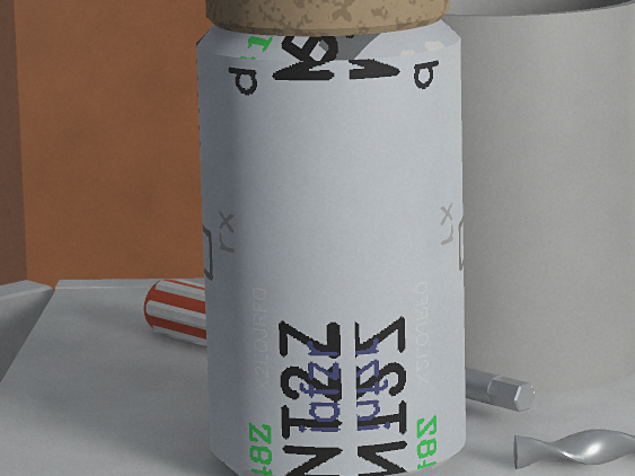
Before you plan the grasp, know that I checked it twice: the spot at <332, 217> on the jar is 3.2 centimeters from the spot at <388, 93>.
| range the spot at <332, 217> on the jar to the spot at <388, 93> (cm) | 3.2 |
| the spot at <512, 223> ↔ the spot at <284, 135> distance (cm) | 11.5 |
